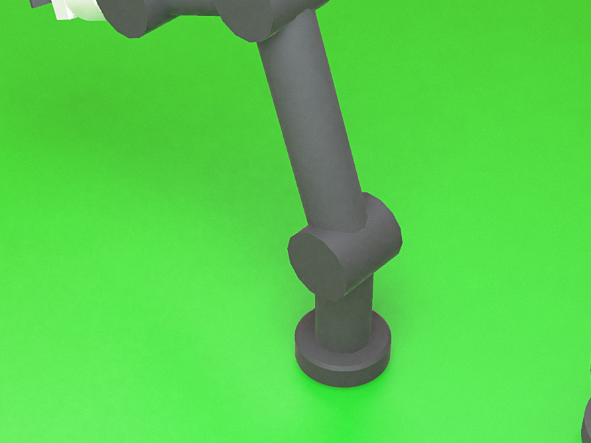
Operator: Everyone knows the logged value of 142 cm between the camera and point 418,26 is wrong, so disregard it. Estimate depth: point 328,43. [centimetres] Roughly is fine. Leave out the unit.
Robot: 201
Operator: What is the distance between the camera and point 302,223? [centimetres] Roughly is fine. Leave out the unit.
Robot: 168
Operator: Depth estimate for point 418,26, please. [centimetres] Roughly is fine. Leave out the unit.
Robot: 204
